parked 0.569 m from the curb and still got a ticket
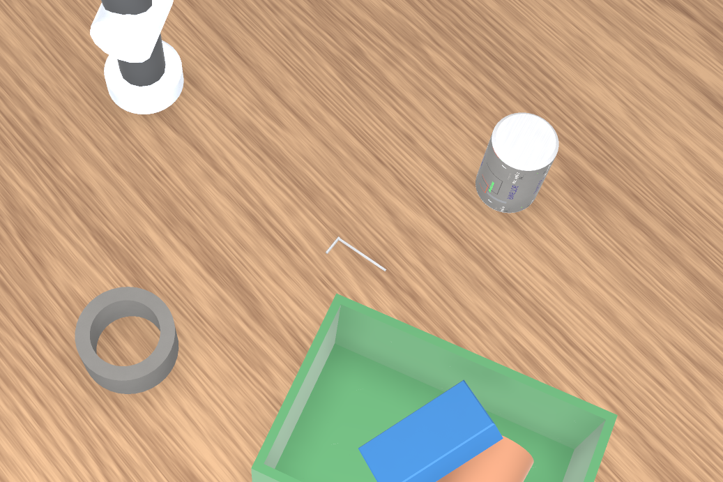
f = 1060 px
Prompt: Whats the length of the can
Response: 0.123 m

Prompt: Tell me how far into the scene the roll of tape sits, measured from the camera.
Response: 1.174 m

